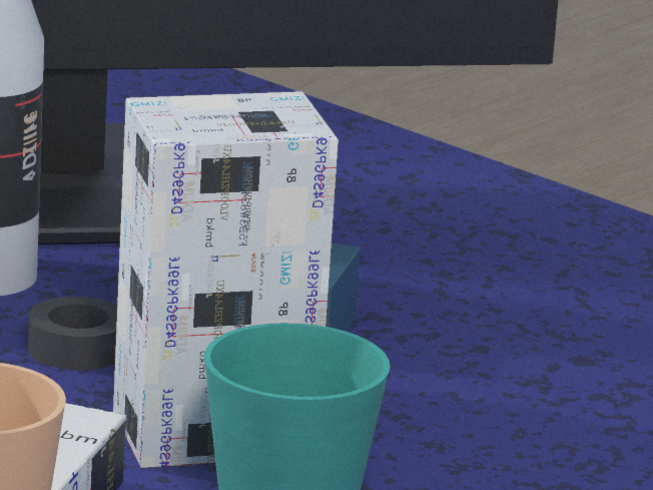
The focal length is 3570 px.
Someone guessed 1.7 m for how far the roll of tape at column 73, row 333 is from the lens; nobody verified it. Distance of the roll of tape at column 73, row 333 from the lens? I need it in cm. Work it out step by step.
Actual size: about 4.6 cm
Edges: (28, 333), (115, 333)
Apparent size = 115 - 28 = 87 px
Distance = focal length * actual size / apparent size = 3570 * 4.6 / 87 = 188.8 cm
